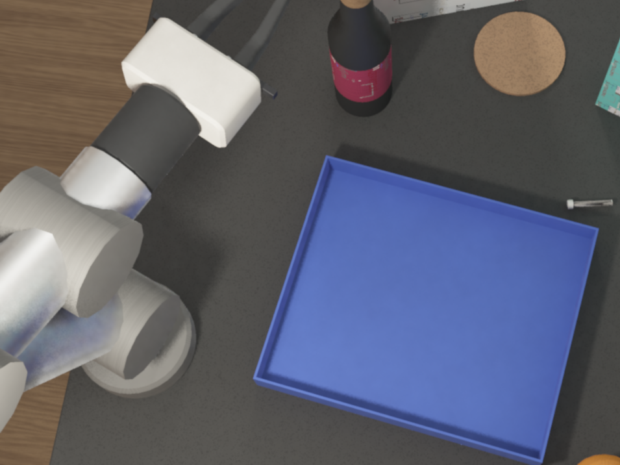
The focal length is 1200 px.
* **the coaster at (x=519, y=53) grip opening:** 9.5 centimeters
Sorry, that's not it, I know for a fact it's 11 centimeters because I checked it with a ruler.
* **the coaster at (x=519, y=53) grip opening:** 11 centimeters
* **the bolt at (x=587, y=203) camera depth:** 140.1 centimeters
